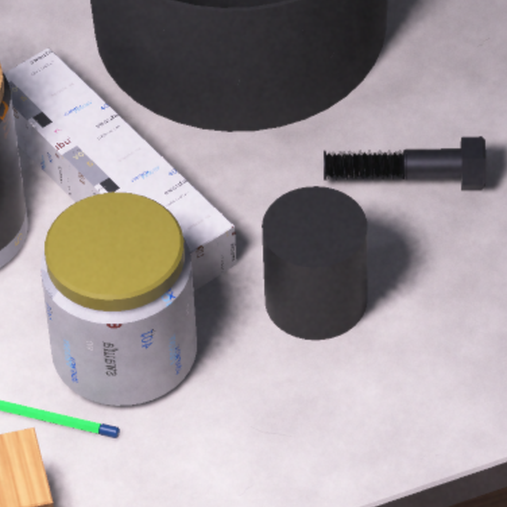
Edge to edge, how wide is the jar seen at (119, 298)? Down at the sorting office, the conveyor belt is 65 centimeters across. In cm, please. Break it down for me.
Depth: about 179.8 cm
Edges: (46, 307), (192, 289)
Size in the image = sqrt((192 - 46)^2 + (307 - 289)^2) = 147 px
Focal length: about 3070 px
Real size = depth * size in the image / focal length = 179.8 * 147 / 3070 = 8.6 cm
